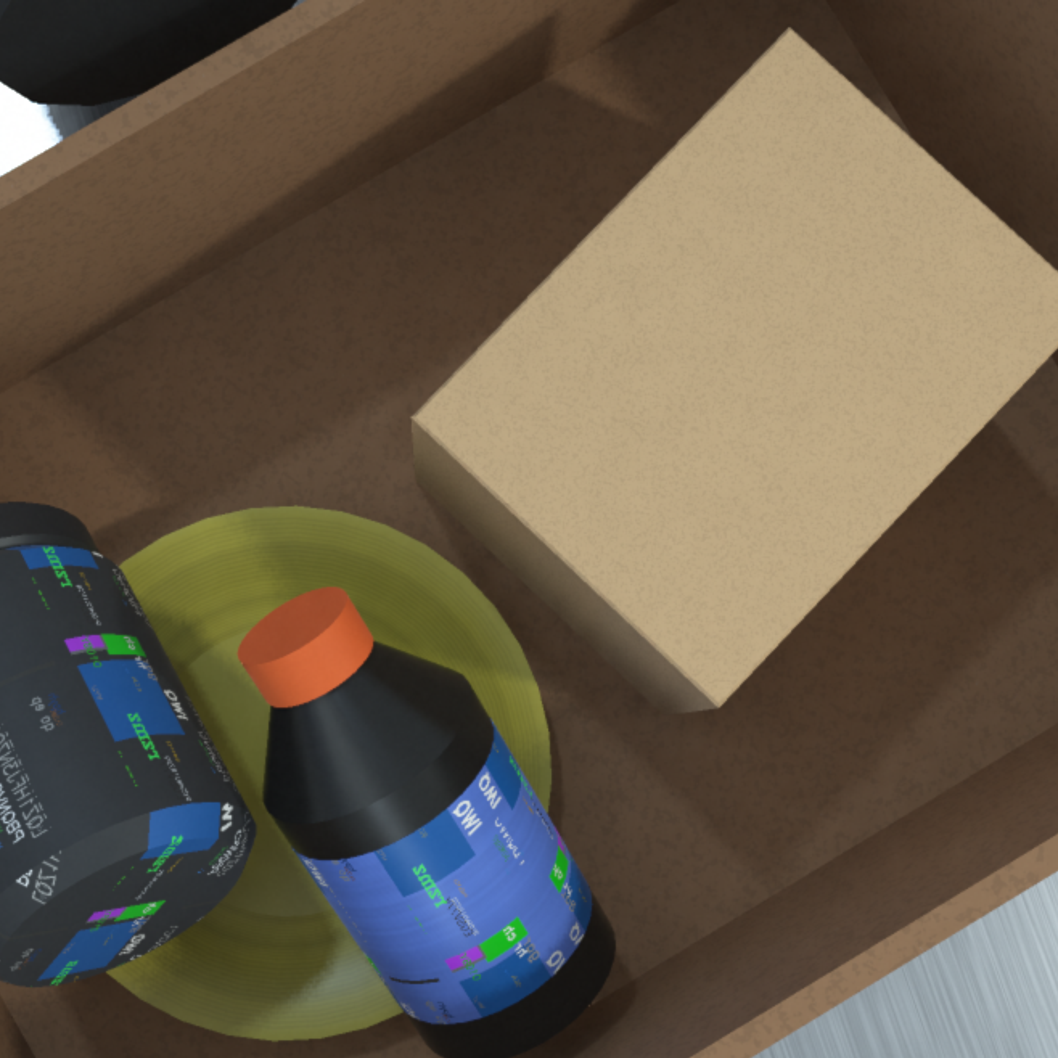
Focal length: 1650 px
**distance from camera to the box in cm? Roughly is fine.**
40cm

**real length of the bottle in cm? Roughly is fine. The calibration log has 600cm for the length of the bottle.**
600cm can't be right. It looks like about 13cm.

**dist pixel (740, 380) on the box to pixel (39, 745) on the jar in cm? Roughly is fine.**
19cm

